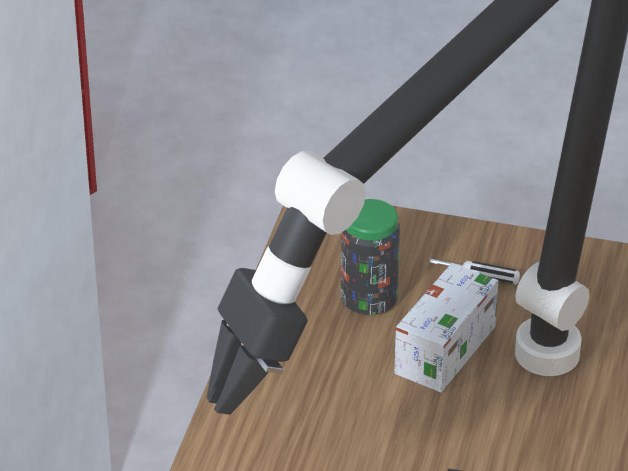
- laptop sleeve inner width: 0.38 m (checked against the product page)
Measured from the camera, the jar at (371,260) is 2.68 m away.
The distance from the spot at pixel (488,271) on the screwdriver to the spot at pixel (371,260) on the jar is 0.18 m.
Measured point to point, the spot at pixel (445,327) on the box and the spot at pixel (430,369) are 0.05 m apart.
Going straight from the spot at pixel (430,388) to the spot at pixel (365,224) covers 0.21 m.
